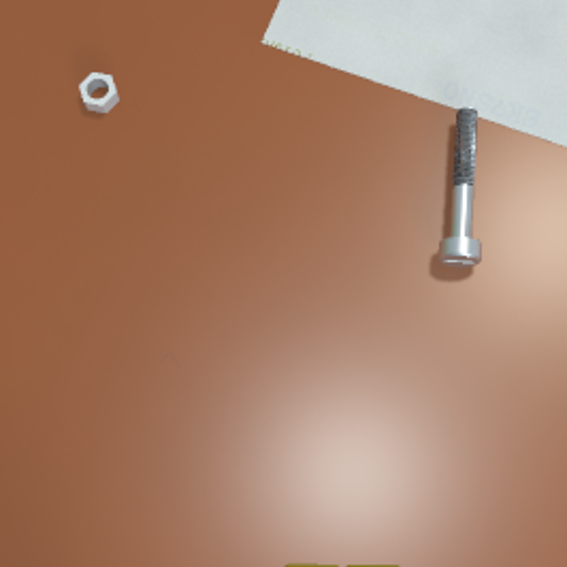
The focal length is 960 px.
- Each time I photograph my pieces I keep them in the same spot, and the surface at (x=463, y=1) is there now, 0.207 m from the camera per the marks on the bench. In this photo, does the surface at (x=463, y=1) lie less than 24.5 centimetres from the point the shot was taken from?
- Yes
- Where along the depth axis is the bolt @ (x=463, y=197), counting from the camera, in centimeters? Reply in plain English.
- The camera is 18.8 centimetres from the bolt @ (x=463, y=197).
